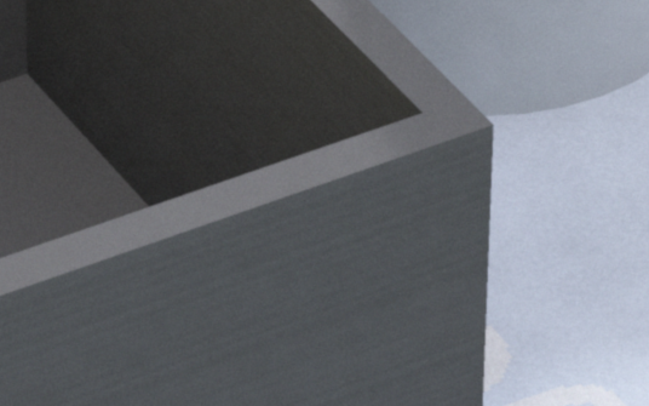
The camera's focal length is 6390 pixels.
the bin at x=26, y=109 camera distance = 86.4 centimetres
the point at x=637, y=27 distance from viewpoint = 87.1 centimetres
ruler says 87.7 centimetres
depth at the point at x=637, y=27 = 87.7 centimetres
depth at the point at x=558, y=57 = 87.2 centimetres
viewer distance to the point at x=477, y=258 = 78.1 centimetres
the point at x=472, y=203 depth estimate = 77.5 centimetres
